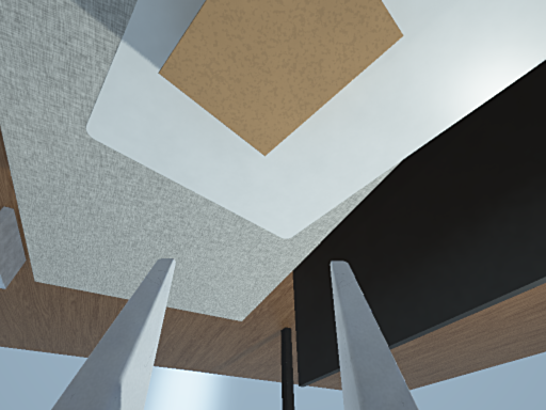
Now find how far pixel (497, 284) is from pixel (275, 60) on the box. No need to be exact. ~21 inches
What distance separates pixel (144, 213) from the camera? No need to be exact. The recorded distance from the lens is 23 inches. 23 inches
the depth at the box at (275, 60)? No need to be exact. ~11 inches
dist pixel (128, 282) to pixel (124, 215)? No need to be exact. ~11 inches
